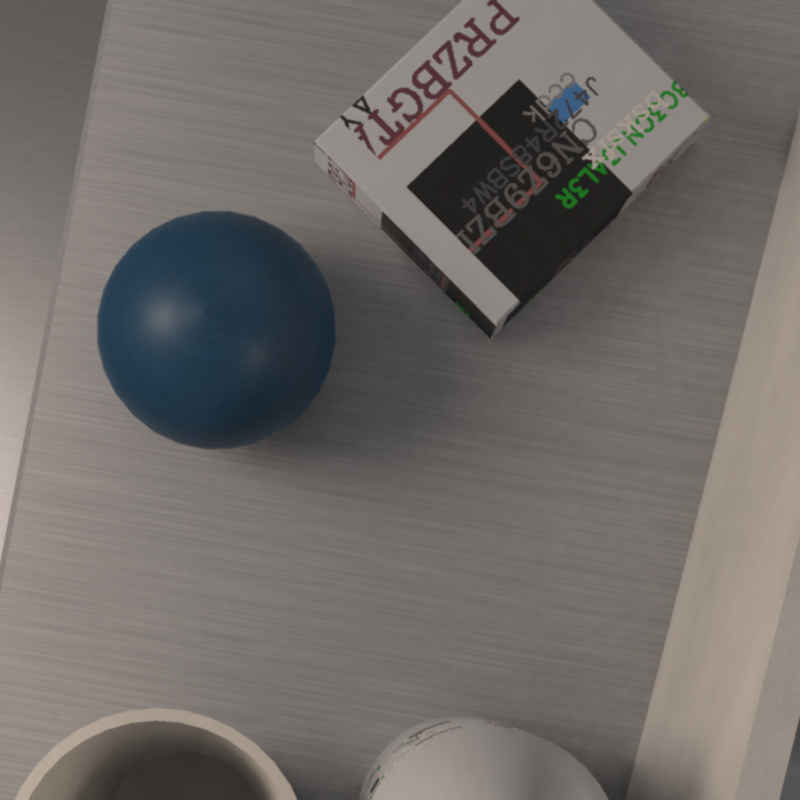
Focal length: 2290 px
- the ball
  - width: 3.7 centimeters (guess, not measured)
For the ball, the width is 6.5 centimeters.
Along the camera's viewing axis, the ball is 60.8 centimeters out.
